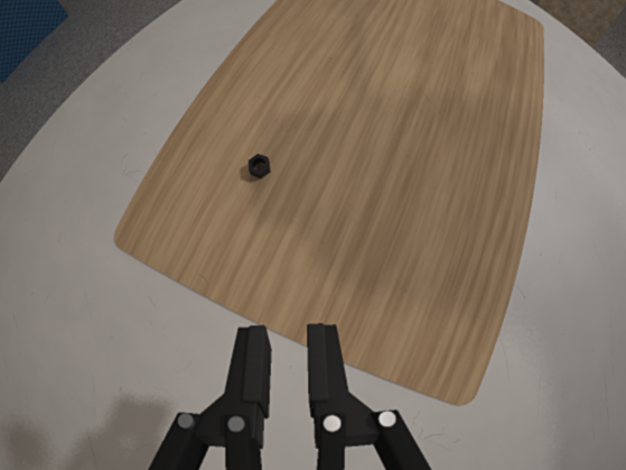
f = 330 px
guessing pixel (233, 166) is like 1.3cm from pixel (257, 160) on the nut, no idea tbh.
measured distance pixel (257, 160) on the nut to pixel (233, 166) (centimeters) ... 2.1
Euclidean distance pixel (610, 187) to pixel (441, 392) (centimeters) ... 27.9
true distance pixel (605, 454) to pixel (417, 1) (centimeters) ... 52.8
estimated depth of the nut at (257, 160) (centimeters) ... 25.7
